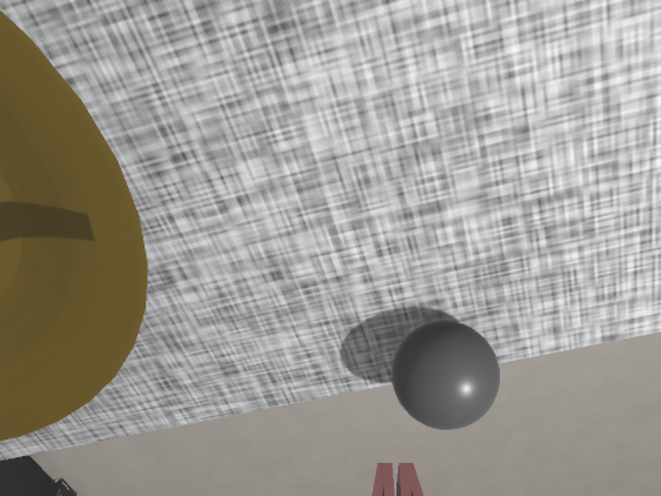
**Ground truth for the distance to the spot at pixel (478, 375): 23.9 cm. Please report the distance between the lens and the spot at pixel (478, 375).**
23.9 cm

